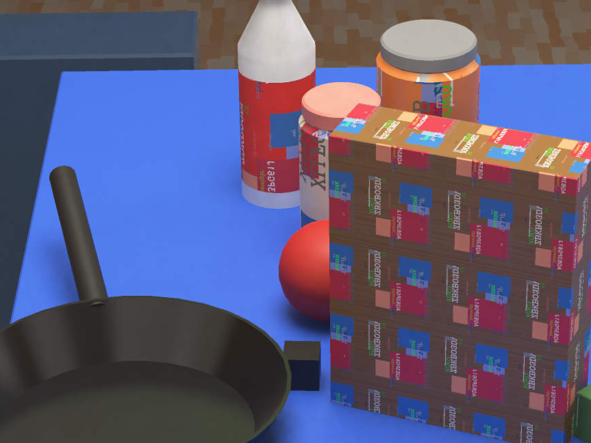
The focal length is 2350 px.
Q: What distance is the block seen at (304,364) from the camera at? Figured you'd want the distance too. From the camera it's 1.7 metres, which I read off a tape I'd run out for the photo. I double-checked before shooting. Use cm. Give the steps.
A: Depth ≈ 170.0 cm (given)
No estimate is needed, so the answer is 170.0 cm.
